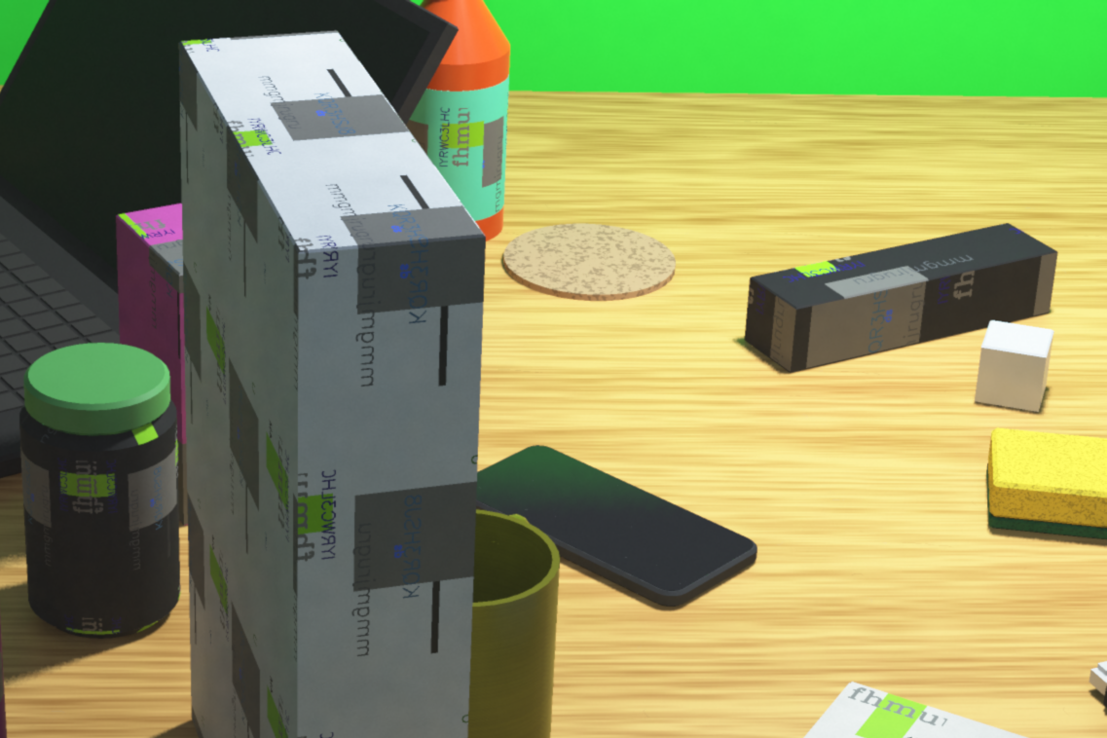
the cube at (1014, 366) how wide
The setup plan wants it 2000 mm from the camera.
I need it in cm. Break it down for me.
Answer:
Depth ≈ 139.7 cm
Edges: (980, 361), (1047, 371)
Size in pixels = √((1047 − 980)² + (371 − 361)²) = 68 px
Focal length ≈ 2710 px
Real size = depth × size in pixels ÷ focal length = 139.7 × 68 ÷ 2710 = 3.5 cm
